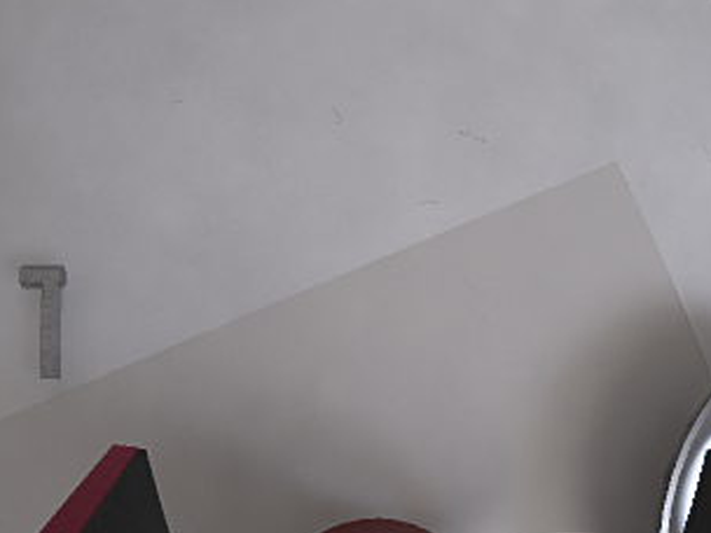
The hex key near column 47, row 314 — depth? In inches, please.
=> 7.5 in
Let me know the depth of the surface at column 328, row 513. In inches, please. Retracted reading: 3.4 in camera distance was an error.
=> 7.7 in
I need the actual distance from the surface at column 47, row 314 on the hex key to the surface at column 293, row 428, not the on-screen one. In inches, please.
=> 3.7 in
